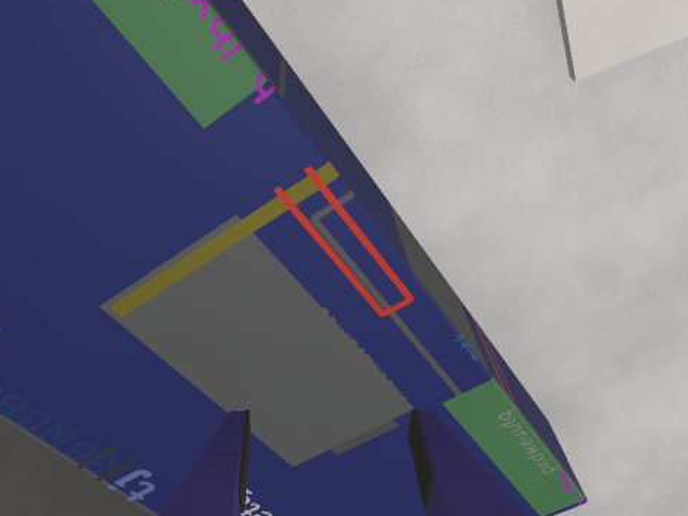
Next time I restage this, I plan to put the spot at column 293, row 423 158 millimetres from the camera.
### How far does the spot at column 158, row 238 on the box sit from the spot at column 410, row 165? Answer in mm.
about 72 millimetres

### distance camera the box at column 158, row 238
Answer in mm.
about 120 millimetres

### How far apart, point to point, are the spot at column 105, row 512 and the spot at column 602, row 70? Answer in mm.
about 633 millimetres

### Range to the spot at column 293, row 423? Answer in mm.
about 159 millimetres

